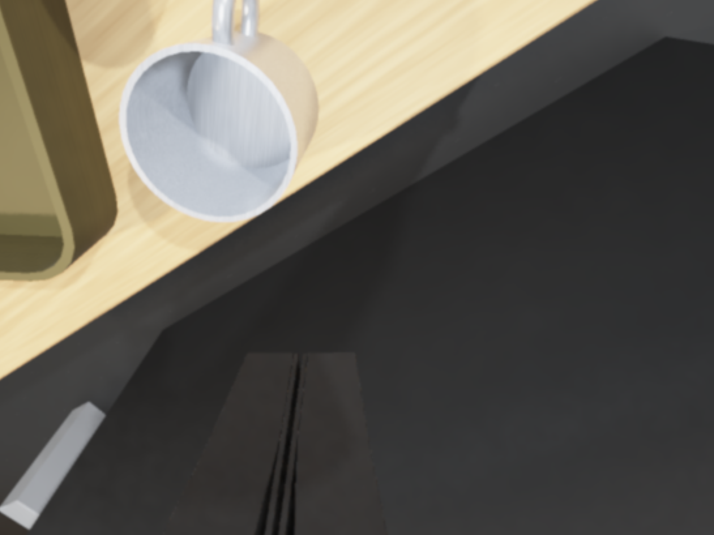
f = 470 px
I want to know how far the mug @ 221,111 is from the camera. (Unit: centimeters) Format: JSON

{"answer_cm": 30.1}

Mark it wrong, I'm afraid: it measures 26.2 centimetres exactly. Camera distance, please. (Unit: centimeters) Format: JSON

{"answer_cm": 26.2}

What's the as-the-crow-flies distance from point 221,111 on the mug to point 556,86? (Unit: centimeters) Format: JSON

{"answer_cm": 86.8}

